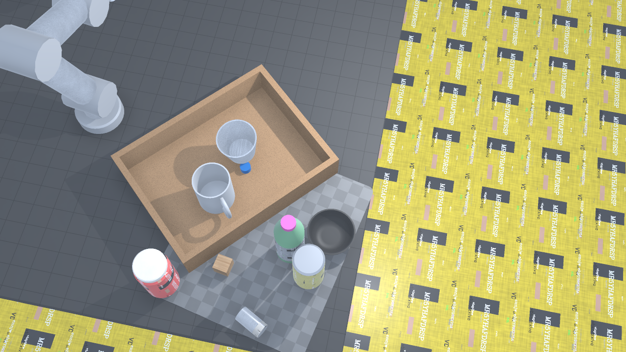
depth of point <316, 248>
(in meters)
around 1.3 m
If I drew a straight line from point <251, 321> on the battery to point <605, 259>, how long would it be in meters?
around 1.4 m
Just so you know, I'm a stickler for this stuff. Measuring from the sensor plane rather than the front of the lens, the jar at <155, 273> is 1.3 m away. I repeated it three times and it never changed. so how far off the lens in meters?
1.3 m
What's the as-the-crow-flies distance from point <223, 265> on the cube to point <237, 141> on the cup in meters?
around 0.3 m
